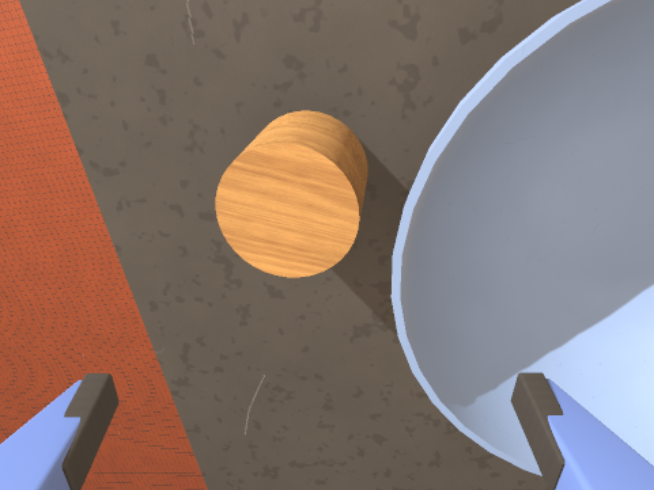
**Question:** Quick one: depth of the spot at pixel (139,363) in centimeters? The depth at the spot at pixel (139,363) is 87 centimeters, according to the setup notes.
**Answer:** 87 centimeters.

